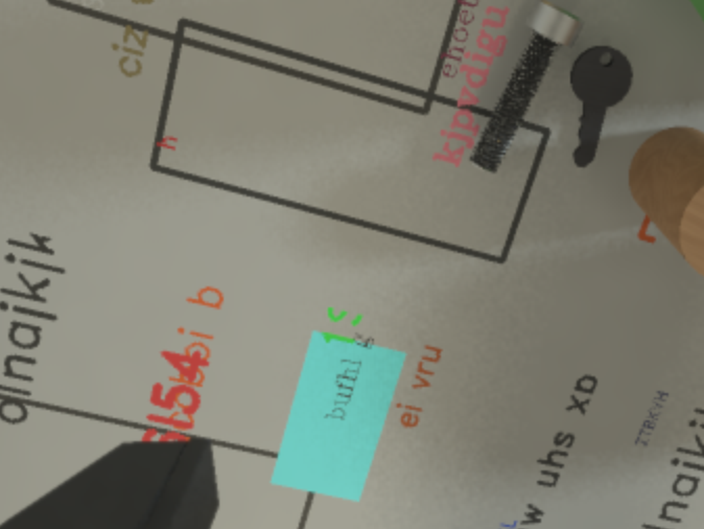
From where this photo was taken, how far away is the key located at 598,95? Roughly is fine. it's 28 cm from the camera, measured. 28 cm
